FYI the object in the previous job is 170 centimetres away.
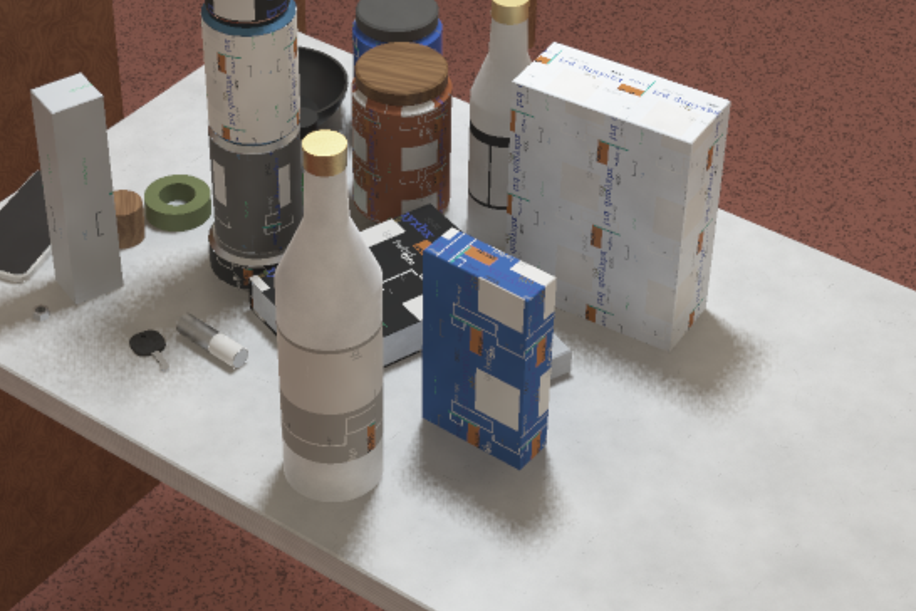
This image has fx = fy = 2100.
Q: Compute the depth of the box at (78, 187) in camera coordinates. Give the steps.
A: Real size ≈ 5.5 cm
Edge pixels: (44, 193), (112, 184)
Size in the image = √((112 − 44)² + (193 − 184)²) = 69 px
Depth = focal length × real size / size in the image = 2100 × 5.5 / 69 = 167.4 cm
